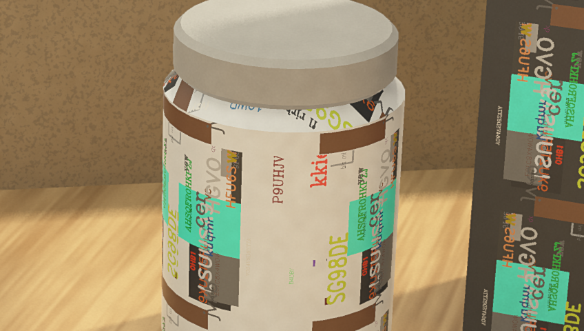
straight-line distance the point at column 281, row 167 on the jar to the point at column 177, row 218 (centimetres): 4.2
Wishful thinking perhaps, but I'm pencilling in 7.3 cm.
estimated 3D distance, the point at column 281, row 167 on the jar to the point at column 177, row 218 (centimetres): 4.2
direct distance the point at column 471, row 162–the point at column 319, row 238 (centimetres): 20.1
